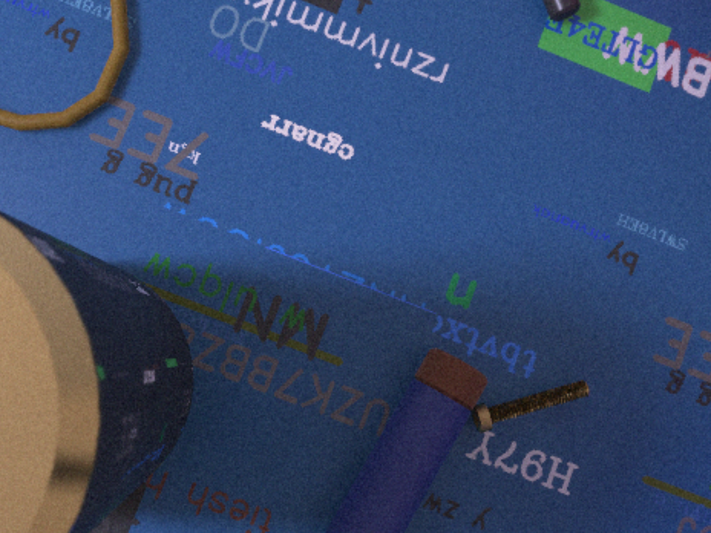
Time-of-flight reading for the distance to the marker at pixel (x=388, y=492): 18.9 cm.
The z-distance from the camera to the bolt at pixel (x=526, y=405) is 20.5 cm.
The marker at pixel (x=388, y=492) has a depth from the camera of 18.9 cm.
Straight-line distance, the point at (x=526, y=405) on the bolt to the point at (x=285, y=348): 6.2 cm.
